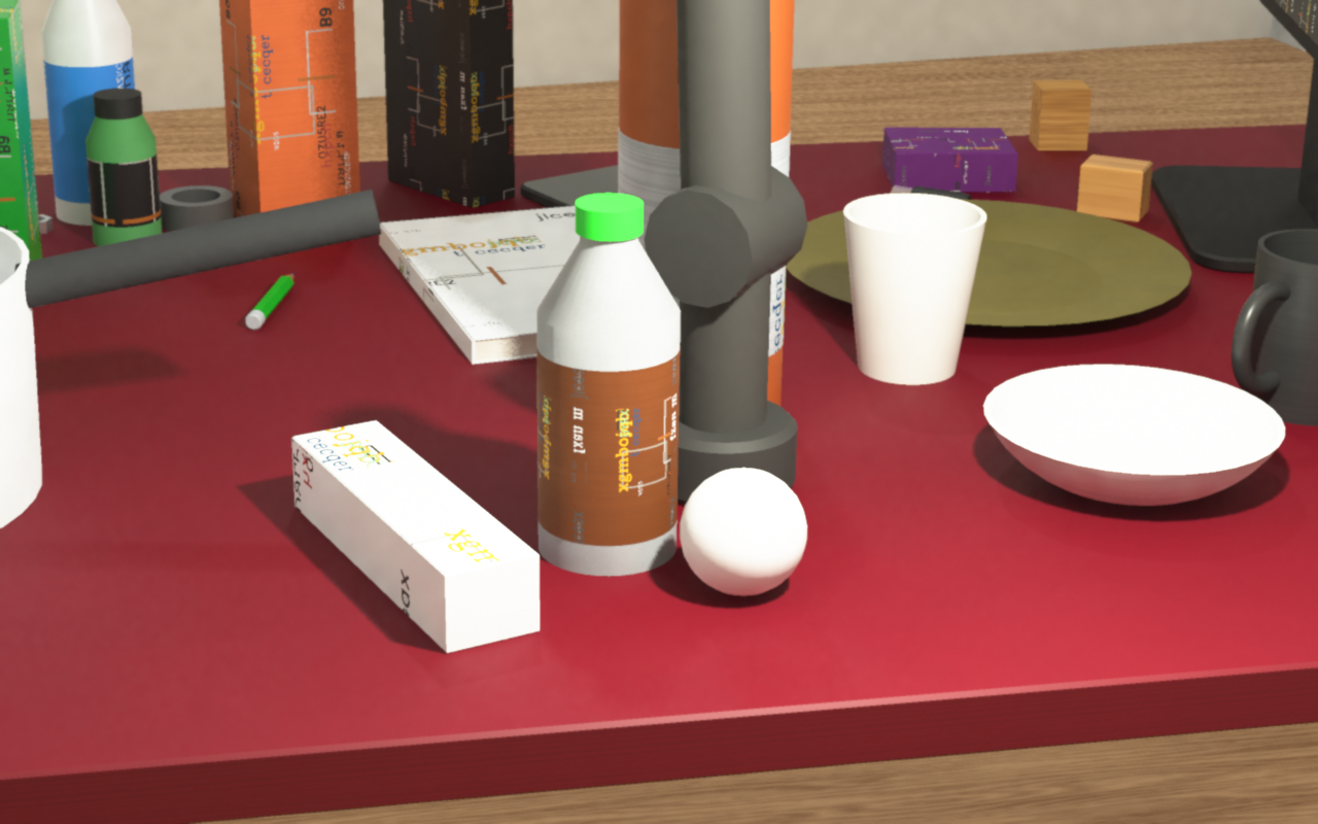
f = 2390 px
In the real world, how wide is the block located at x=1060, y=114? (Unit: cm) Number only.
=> 4.3
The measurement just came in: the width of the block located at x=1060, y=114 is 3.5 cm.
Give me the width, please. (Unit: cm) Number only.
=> 3.5
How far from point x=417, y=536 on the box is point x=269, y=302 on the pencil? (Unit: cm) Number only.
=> 33.7
